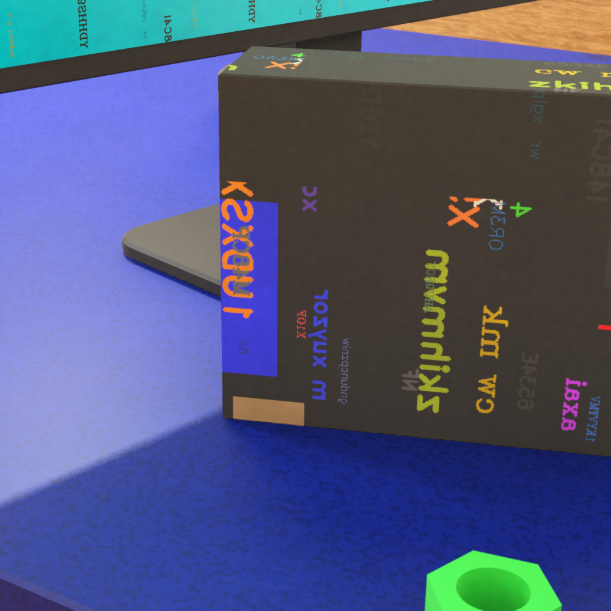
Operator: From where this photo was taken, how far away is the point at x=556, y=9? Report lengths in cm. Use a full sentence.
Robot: The camera is separated from the point at x=556, y=9 by 422.9 centimetres.
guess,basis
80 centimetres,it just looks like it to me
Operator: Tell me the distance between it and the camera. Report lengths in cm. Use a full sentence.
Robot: Seen from the camera, the point at x=556, y=9 lies at a depth of 422.9 centimetres.
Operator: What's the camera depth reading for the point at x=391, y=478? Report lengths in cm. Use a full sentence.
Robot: Relative to the camera, the point at x=391, y=478 sits at a depth of 49.6 centimetres.
